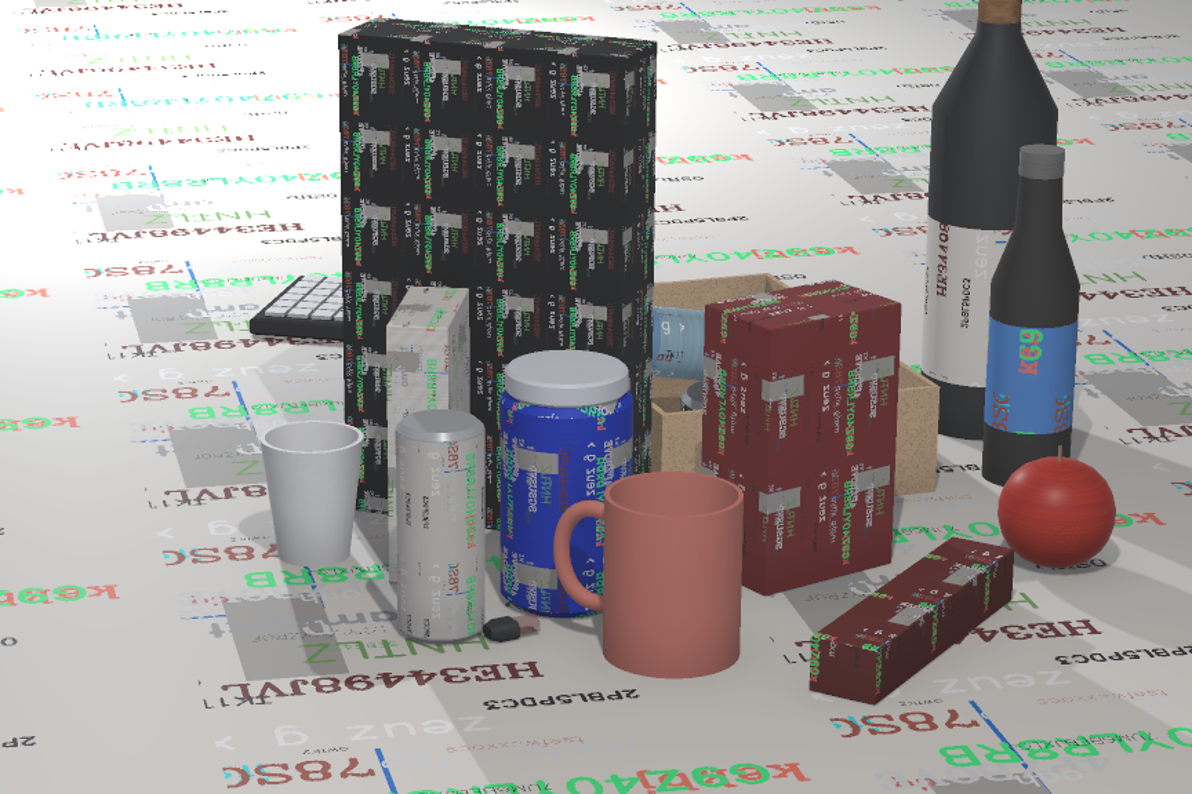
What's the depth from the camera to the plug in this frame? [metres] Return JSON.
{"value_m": 1.96}
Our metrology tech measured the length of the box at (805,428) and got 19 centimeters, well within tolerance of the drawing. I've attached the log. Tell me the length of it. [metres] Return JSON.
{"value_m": 0.19}
